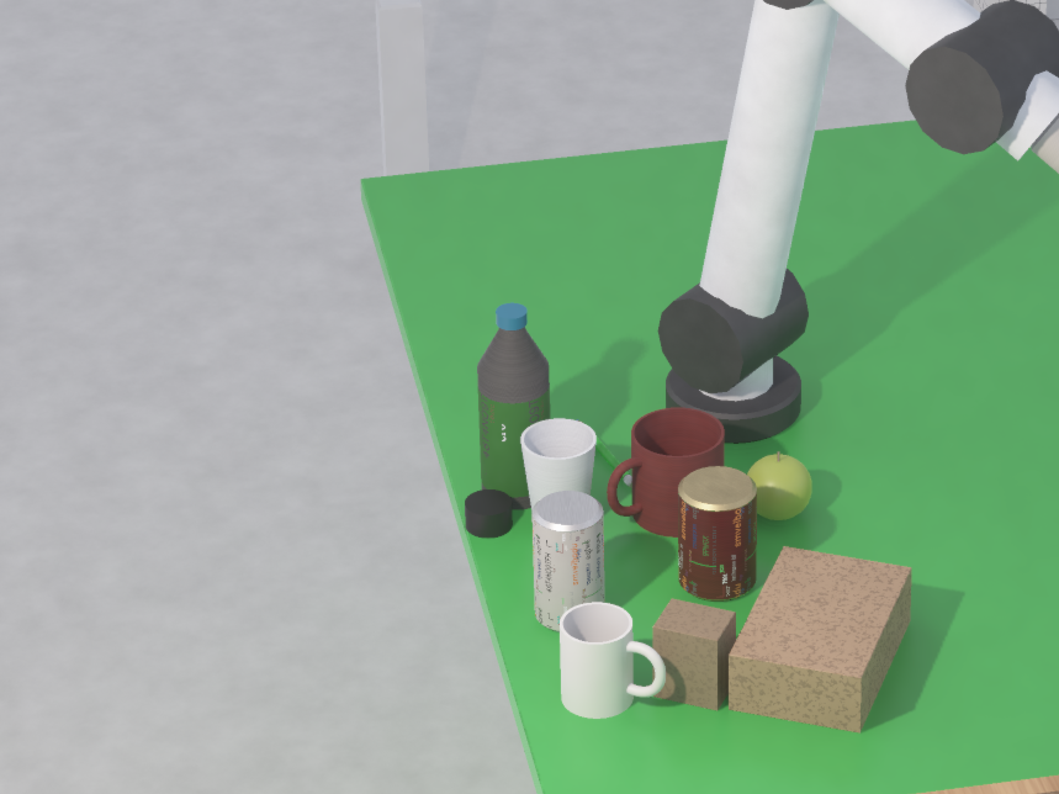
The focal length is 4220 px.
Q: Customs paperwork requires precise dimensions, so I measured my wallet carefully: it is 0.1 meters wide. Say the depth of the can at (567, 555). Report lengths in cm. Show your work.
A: Real span ≈ 6.4 cm
Edges: (534, 562), (603, 560)
Apparent span = √((603 - 534)² + (562 - 560)²) = 69 px
Distance from the camera = focal length · real span / apparent span = 4220 · 6.4 / 69 = 391.4 cm
